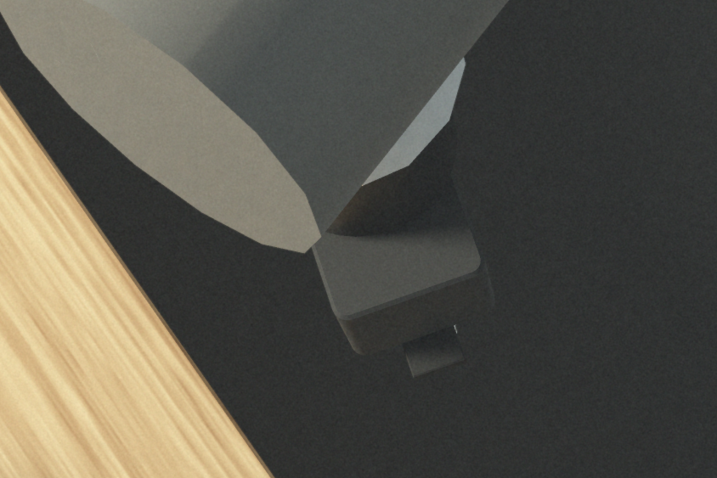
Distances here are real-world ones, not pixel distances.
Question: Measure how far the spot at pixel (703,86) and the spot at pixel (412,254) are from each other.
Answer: roughly 1301 millimeters

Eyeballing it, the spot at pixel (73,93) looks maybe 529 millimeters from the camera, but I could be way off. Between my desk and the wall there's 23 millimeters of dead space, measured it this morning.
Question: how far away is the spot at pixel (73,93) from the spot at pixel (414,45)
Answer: roughly 103 millimeters

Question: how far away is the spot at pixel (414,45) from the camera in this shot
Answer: roughly 515 millimeters

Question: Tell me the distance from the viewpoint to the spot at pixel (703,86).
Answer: roughly 1924 millimeters

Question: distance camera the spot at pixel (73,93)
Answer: roughly 563 millimeters

